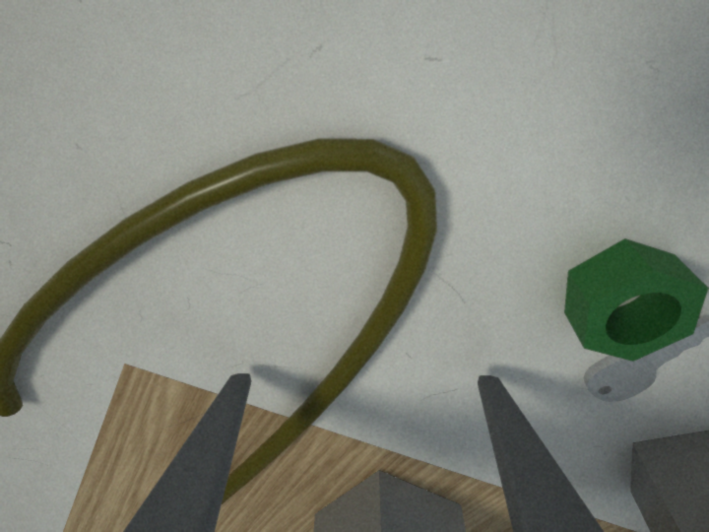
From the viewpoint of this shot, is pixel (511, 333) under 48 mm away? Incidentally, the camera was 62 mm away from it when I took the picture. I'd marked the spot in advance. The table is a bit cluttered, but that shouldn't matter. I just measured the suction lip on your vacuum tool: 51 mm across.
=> No.
